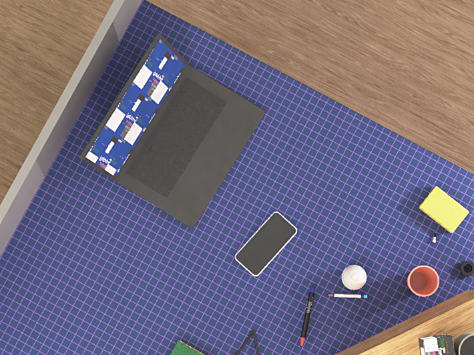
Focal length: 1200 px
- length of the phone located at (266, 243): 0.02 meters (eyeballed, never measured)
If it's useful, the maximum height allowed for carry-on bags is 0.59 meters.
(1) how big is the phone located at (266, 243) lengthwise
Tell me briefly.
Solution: The span of the phone located at (266, 243) along its longest direction is 0.14 meters.
